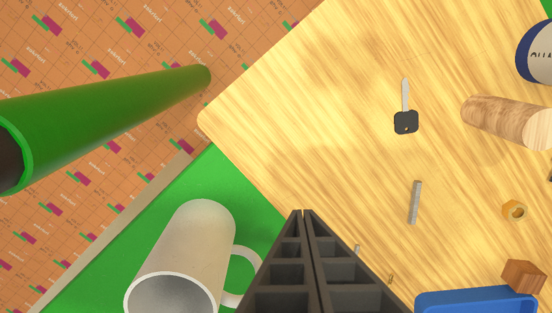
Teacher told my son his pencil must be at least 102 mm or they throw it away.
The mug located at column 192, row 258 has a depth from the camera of 237 mm.
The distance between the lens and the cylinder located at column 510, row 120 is 233 mm.
